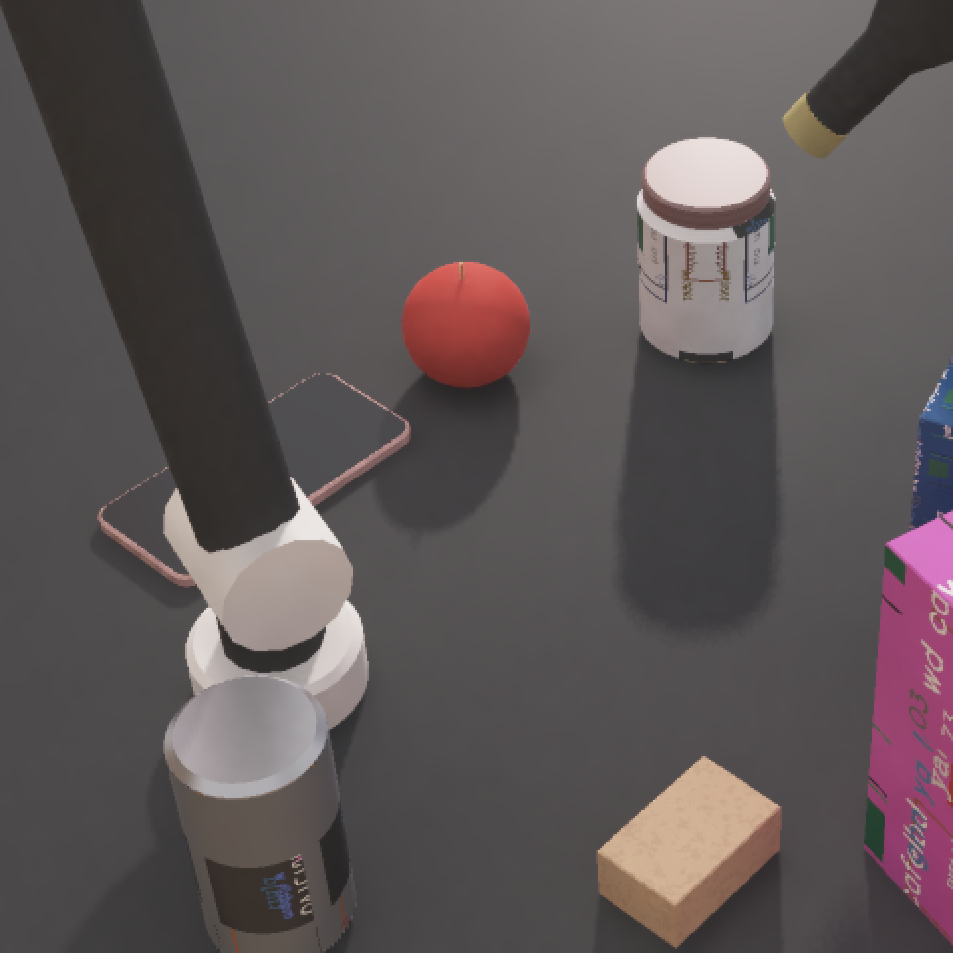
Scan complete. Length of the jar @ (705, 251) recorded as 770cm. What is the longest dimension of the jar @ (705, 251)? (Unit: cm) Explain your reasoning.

770cm can't be right, so I'll go by the picture.
Distance from the camera ≈ 127.2 cm
Opposite edges: (706, 139), (706, 362)
Apparent size = 362 - 139 = 223 px
Focal length ≈ 2280 px
True size = distance from the camera · apparent size / focal length = 127.2 · 223 / 2280 = 12.4 cm
